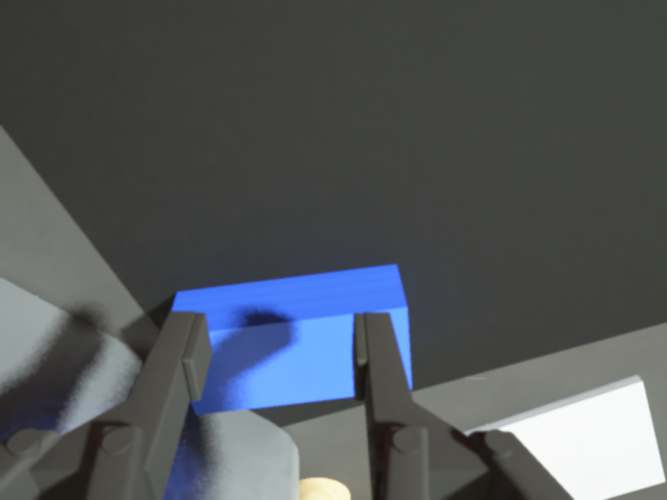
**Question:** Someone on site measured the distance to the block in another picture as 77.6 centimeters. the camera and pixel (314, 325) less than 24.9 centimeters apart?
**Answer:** yep

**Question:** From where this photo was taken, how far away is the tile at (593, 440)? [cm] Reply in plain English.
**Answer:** Its depth is about 21.2 centimeters.

